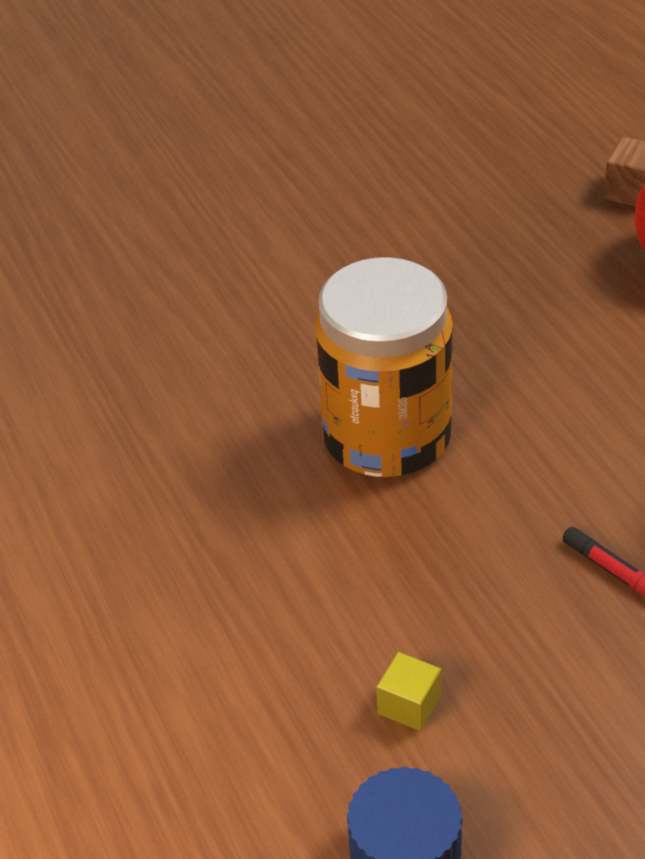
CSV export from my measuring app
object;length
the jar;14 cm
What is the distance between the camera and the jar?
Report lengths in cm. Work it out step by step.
Actual size = 14.0 cm (your figure)
Edges: (383, 257), (383, 476)
Size in the image = 476 − 257 = 219 px
Focal length ≈ 1600 px
Distance from the camera = focal length × actual size / size in the image = 1600 × 14.0 / 219 = 102.3 cm
